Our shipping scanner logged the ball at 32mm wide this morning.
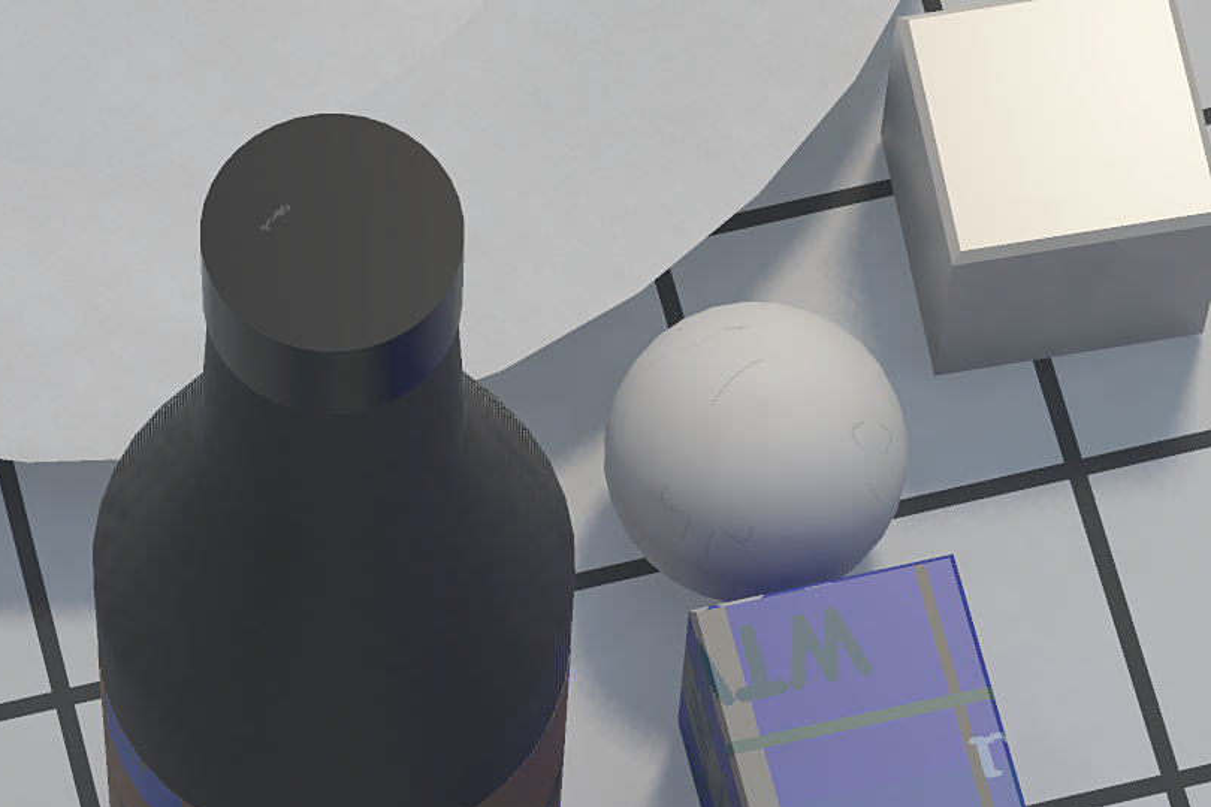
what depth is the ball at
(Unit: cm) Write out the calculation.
Real span ≈ 3.2 cm, as given
Edges: (606, 479), (902, 415)
Apparent span = √((902 - 606)² + (479 - 415)²) = 303 px
Focal length ≈ 7810 px
Distance = focal length × real span / apparent span = 7810 × 3.2 / 303 = 82.5 cm
